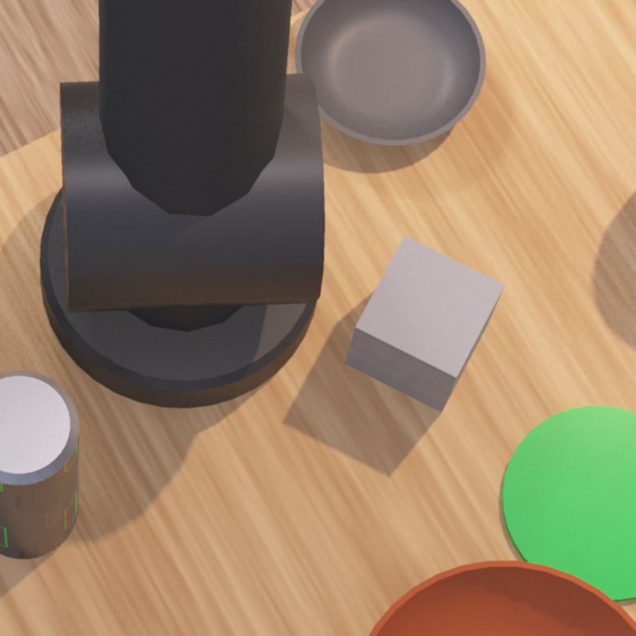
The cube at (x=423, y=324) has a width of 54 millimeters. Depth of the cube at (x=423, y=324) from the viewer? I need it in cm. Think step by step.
True size = 5.4 cm (your figure)
Endpoints: (371, 297), (474, 349)
Size in the image = √((474 − 371)² + (349 − 297)²) = 115 px
Focal length ≈ 2700 px
Distance = focal length × true size / size in the image = 2700 × 5.4 / 115 = 126.8 cm
